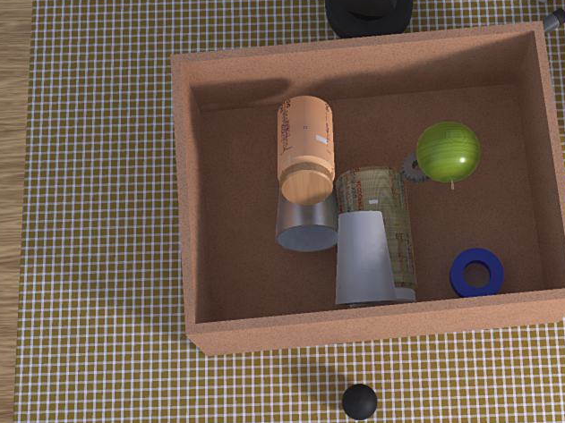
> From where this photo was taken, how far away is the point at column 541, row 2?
About 147 cm
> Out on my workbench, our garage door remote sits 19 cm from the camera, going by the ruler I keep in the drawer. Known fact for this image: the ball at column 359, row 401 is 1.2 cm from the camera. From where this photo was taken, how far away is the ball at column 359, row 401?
That 1.2 cm doesn't fit this picture. I'd estimate 133 cm.
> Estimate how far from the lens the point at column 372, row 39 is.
About 129 cm
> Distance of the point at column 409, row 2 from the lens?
About 144 cm
